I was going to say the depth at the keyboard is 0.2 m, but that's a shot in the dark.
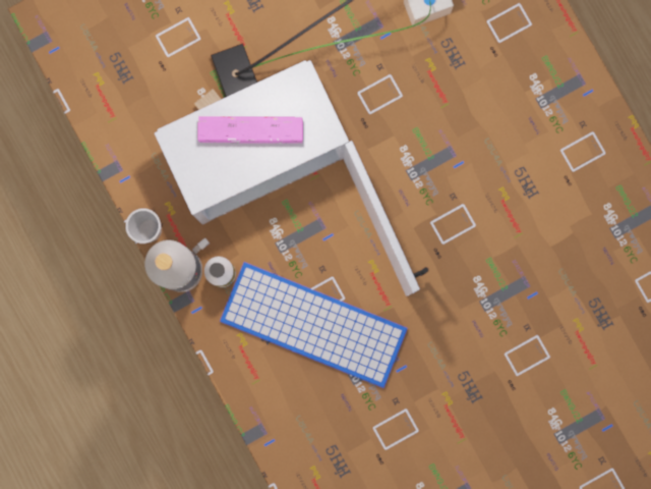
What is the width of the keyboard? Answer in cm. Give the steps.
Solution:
Distance ≈ 283.1 cm
Opposite edges: (302, 353), (325, 296)
Apparent span = √((325 - 302)² + (353 - 296)²) = 61 px
Focal length ≈ 1400 px
Real span = distance × apparent span / focal length = 283.1 × 61 / 1400 = 12.3 cm
